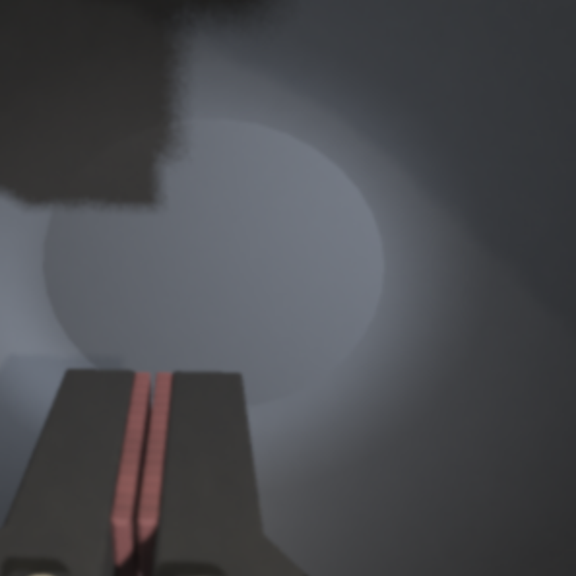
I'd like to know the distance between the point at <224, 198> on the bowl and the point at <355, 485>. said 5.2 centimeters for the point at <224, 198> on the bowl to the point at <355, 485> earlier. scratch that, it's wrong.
Approximately 7.2 centimeters
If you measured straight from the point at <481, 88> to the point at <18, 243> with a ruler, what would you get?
Approximately 9 centimeters
